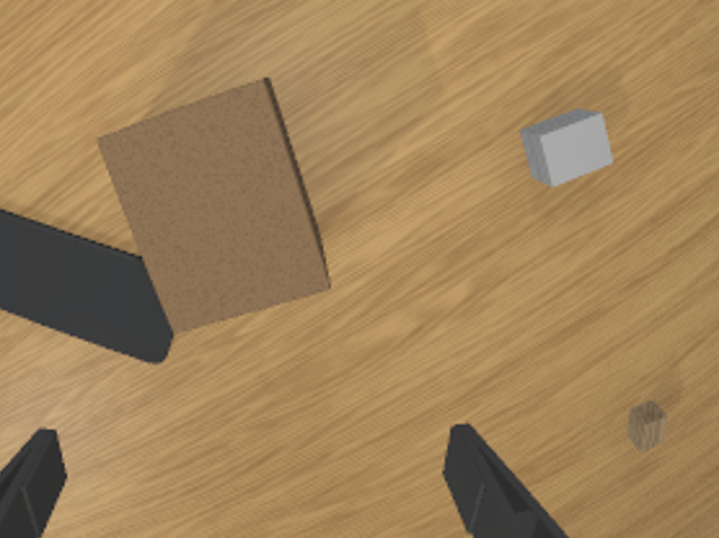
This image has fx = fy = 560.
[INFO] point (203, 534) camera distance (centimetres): 45
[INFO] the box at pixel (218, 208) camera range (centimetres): 26
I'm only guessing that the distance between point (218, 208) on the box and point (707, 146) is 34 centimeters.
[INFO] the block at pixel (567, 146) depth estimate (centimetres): 33.4
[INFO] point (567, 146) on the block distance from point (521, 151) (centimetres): 3.9
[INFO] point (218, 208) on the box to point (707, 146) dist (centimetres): 37.1
